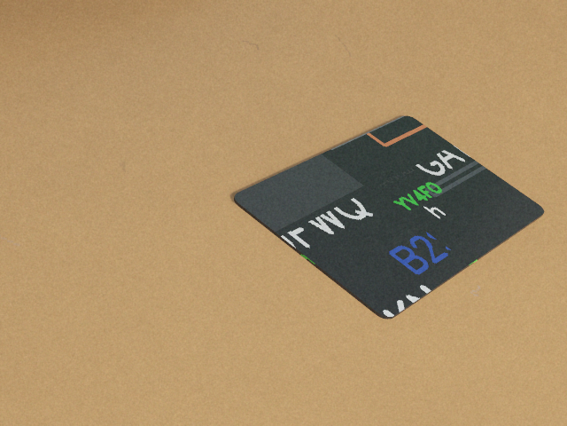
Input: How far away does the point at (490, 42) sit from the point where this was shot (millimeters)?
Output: 431 millimetres
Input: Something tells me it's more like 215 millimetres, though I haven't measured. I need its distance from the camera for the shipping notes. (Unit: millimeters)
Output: 431 millimetres
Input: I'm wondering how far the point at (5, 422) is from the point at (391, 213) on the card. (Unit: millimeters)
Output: 132 millimetres
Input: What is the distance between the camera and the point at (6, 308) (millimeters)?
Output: 254 millimetres
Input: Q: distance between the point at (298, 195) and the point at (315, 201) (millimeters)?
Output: 5 millimetres
